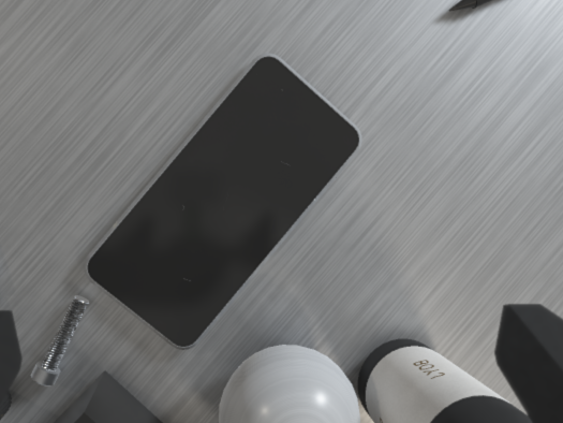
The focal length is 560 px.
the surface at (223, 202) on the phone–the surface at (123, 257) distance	56 mm
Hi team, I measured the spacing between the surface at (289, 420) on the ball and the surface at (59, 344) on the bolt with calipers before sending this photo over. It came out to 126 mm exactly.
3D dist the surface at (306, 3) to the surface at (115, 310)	194 mm
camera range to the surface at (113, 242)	285 mm
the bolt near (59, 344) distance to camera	283 mm
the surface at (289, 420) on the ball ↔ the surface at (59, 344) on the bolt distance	126 mm
